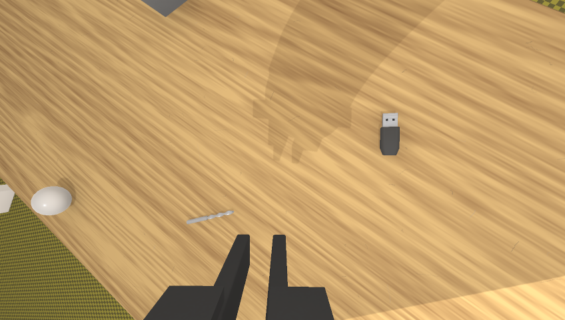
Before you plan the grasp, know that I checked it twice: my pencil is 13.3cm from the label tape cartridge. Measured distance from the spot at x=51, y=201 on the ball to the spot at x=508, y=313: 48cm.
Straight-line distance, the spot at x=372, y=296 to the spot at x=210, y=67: 27.3cm.
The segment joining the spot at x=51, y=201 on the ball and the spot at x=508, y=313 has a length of 48cm.
